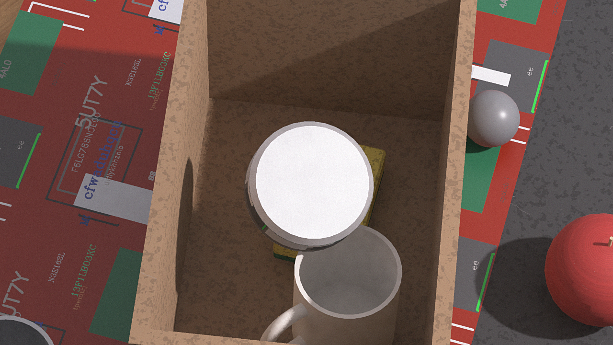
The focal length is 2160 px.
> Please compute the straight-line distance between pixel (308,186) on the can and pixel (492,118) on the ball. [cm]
In the real scene, pixel (308,186) on the can and pixel (492,118) on the ball are separated by 20 cm, point to point.
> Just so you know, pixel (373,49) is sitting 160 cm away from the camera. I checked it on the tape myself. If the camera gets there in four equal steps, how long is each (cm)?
It works out to 40 cm.
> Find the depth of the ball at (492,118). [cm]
The distance between the lens and the ball at (492,118) is 164 cm.
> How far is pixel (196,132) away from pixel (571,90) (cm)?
From pixel (196,132) to pixel (571,90) it is 31 cm.
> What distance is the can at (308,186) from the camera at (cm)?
The can at (308,186) is at a depth of 149 cm.
